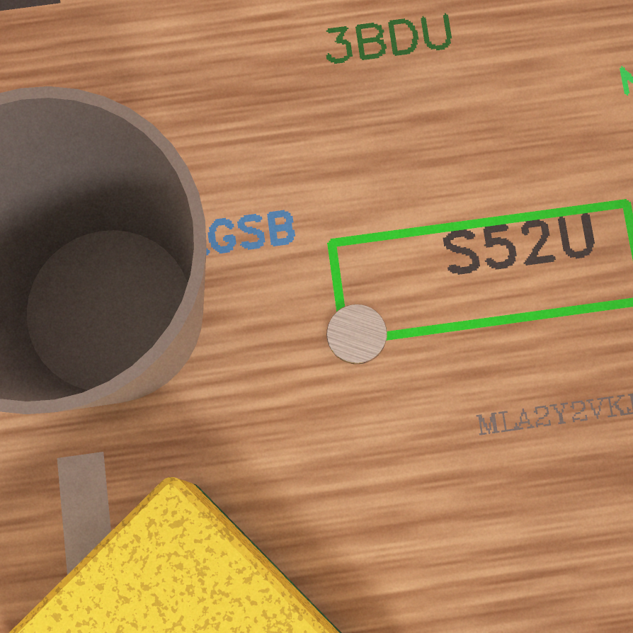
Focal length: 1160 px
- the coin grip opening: 1.8 centimetres
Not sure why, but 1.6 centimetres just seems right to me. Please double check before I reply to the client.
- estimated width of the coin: 1.8 centimetres
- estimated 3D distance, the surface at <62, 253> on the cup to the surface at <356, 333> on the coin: 9.4 centimetres
